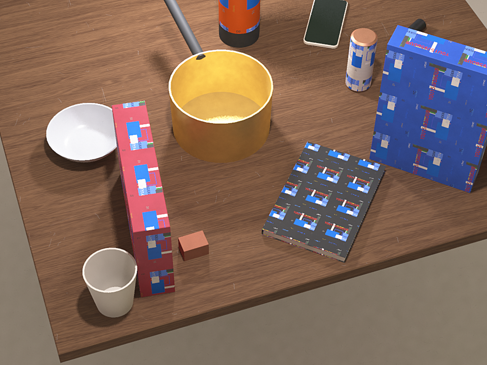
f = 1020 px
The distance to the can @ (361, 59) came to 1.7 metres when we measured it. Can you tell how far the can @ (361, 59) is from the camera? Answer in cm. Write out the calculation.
Depth = 170.0 cm (your figure)
No estimate is needed, so the answer is 170.0 cm.
